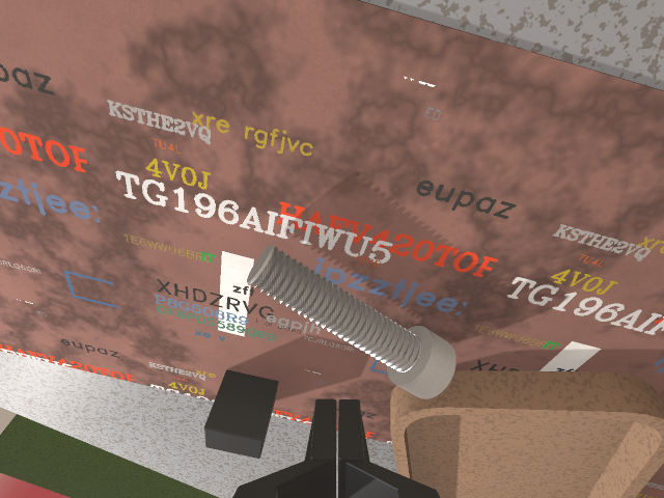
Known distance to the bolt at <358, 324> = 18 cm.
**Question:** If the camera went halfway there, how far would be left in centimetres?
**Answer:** 9

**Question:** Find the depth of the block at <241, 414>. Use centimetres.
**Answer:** 24

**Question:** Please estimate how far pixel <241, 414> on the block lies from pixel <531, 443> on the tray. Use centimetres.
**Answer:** 20

